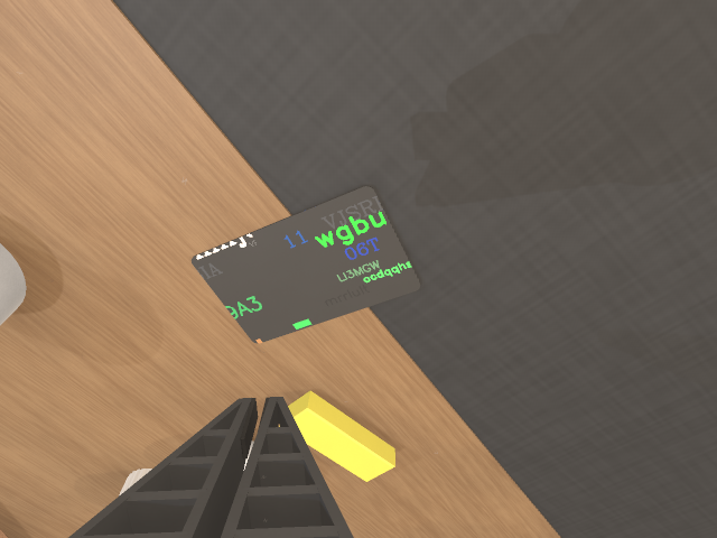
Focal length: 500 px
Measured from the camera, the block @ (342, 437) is 25.8 centimetres away.
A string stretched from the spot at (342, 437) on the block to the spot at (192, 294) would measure 10.6 centimetres.
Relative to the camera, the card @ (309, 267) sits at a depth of 21.3 centimetres.
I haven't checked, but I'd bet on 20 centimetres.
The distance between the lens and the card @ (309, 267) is 21.3 centimetres.
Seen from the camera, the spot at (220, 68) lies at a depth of 17.1 centimetres.
